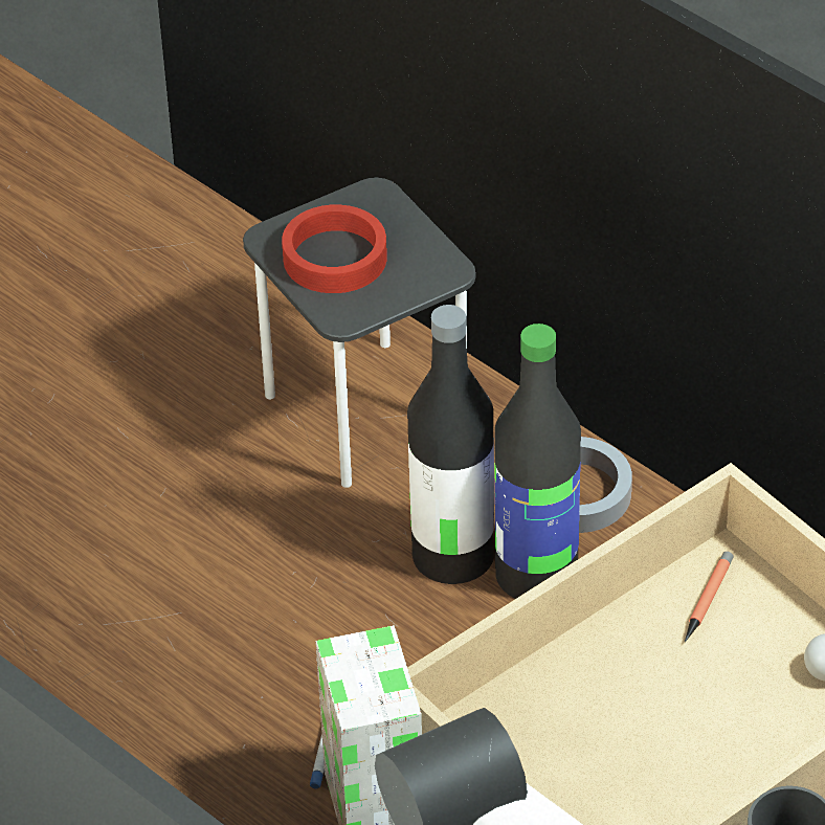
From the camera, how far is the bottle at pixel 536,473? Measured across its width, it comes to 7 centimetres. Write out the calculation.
Real size = 7.0 cm (as stated)
Edges: (494, 461), (579, 461)
Size in the image = 579 - 494 = 85 px
Focal length ≈ 3150 px
Distance = focal length * real size / size in the image = 3150 * 7.0 / 85 = 259.4 cm
